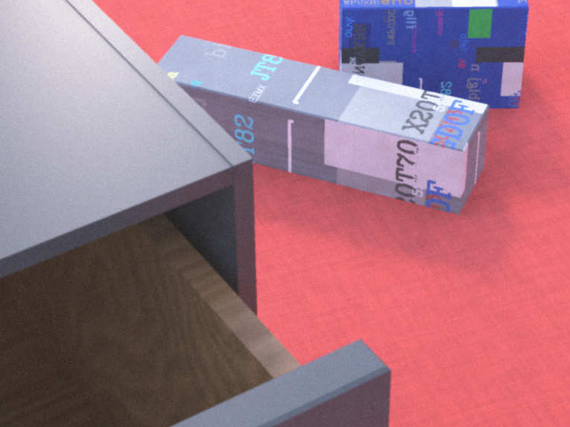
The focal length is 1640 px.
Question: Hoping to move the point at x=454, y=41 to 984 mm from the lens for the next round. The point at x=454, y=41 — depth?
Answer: about 914 mm

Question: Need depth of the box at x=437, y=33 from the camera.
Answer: about 911 mm

